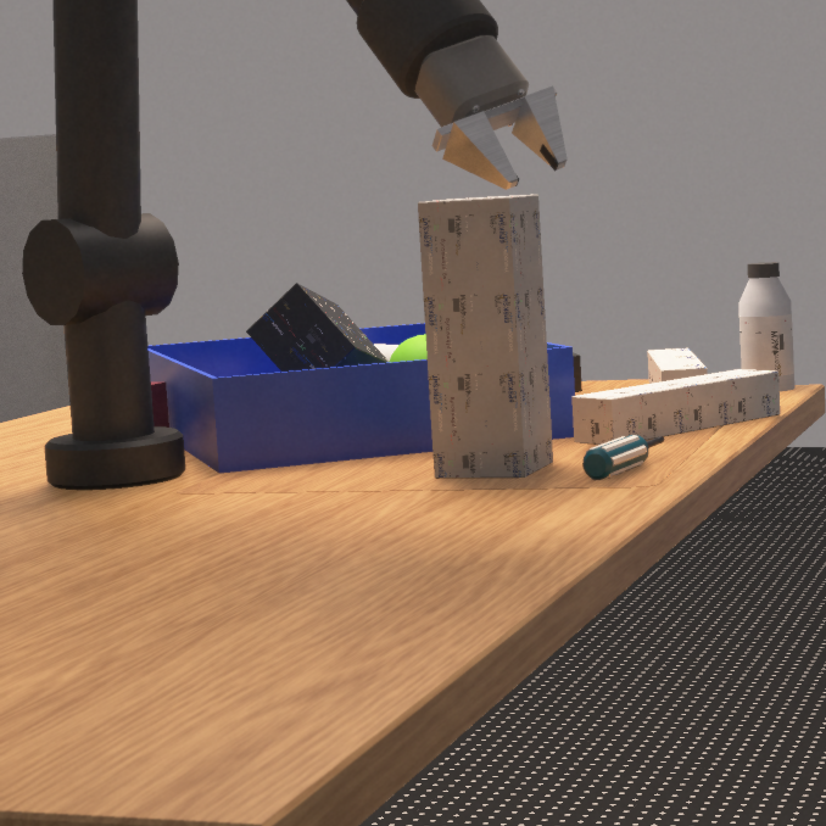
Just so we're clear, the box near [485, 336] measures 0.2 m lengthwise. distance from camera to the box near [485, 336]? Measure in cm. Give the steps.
Physical size = 20.0 cm, as given
Opposite edges: (477, 197), (493, 477)
Size in pixels = √((493 - 477)² + (477 - 197)²) = 280 px
Focal length ≈ 1980 px
Distance = focal length · physical size / size in pixels = 1980 · 20.0 / 280 = 141.4 cm
